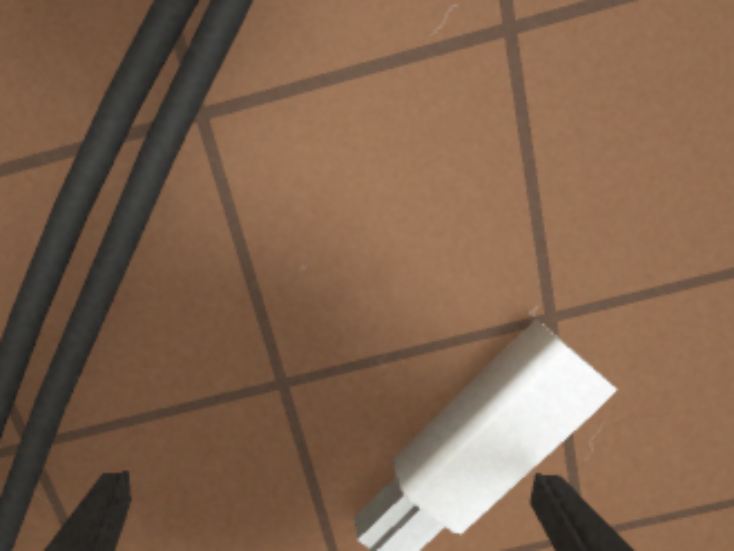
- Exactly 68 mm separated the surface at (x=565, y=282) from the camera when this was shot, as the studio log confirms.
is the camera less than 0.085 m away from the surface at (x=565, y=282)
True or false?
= True
